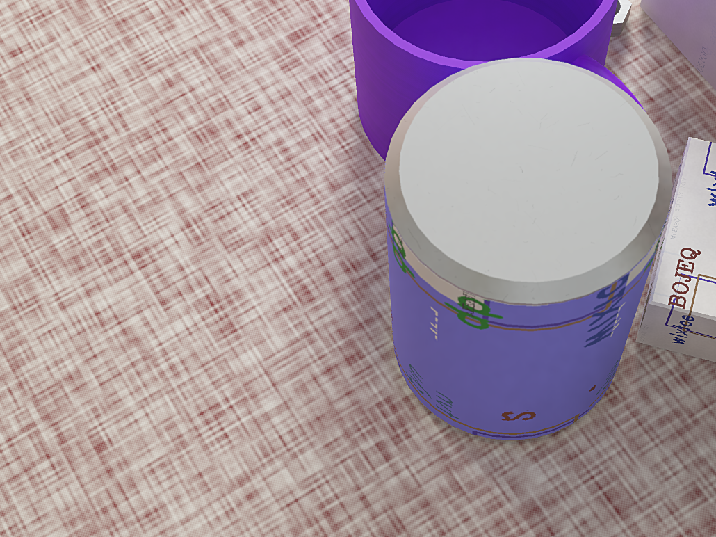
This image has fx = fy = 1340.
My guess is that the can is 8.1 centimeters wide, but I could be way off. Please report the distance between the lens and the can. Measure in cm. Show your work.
Actual size ≈ 7.3 cm
Edges: (385, 204), (643, 289)
Size in the image = √((643 − 385)² + (289 − 204)²) = 272 px
Depth = focal length × actual size / size in the image = 1340 × 7.3 / 272 = 36.0 cm
